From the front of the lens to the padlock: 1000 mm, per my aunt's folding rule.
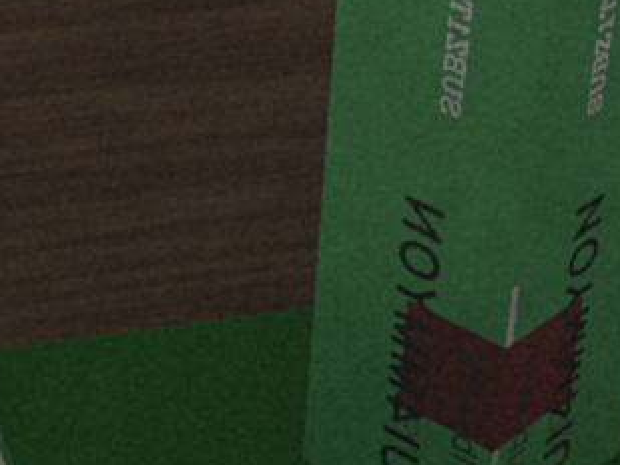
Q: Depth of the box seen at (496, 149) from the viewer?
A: It's about 727 mm away.
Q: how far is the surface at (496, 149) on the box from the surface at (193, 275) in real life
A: That's roughly 481 mm.
